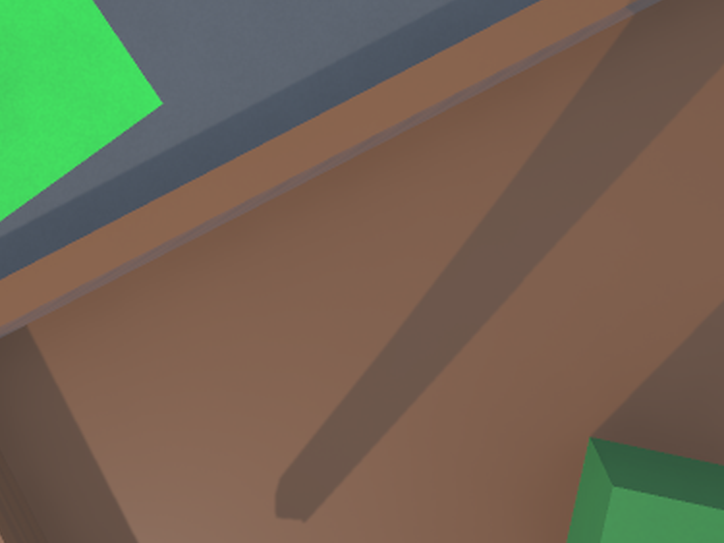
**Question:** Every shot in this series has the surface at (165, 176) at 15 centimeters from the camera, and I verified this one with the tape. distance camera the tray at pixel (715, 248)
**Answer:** 12.8 centimeters

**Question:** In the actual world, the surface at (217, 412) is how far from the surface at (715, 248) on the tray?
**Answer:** 9.9 centimeters

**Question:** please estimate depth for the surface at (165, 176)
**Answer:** 15 centimeters

